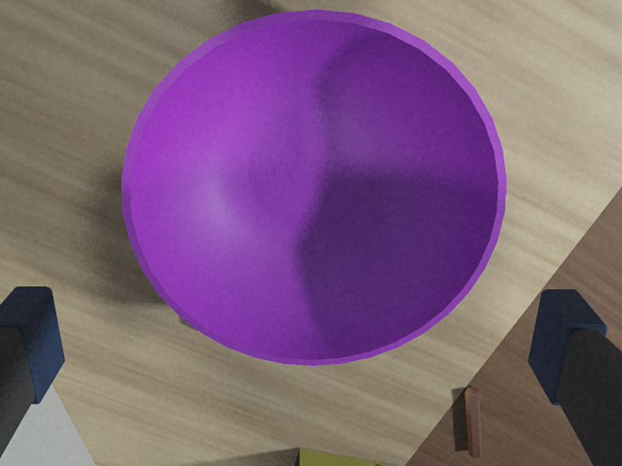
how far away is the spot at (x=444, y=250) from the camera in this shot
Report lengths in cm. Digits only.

24

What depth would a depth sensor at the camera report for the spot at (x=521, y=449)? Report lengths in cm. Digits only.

33

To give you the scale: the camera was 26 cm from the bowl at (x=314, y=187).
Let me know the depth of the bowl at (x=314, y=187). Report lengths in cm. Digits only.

26

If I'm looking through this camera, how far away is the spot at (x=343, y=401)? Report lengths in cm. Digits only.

32

